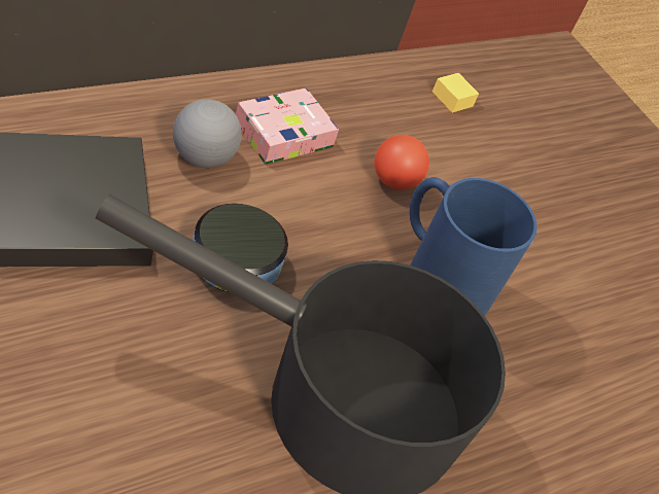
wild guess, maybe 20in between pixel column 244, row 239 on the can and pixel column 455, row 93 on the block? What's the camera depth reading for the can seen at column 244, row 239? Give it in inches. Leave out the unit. 31.7
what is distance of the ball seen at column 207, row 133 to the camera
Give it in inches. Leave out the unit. 33.5
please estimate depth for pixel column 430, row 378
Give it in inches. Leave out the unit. 31.3
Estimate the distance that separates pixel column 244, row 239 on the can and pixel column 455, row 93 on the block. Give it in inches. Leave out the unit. 14.6
